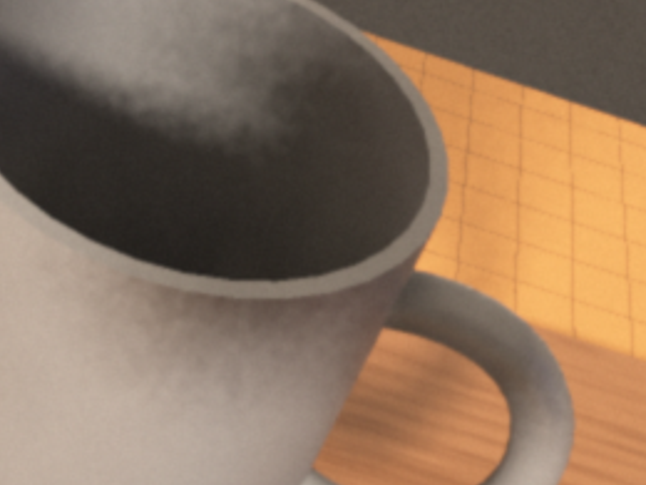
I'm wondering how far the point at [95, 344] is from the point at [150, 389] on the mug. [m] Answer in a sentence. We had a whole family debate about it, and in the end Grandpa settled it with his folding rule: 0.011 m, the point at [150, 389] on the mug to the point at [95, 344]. The segment joining the point at [150, 389] on the mug and the point at [95, 344] has a length of 0.011 m.
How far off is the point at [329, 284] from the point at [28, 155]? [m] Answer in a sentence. Going straight from the point at [28, 155] to the point at [329, 284] covers 0.089 m.
